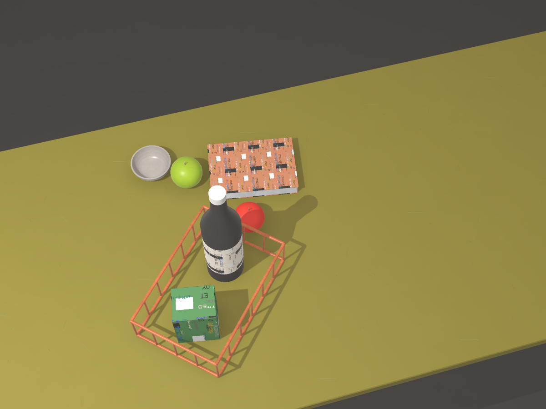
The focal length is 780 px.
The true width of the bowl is 0.09 metres.
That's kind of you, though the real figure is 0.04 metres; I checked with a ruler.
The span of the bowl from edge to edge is 0.04 metres.
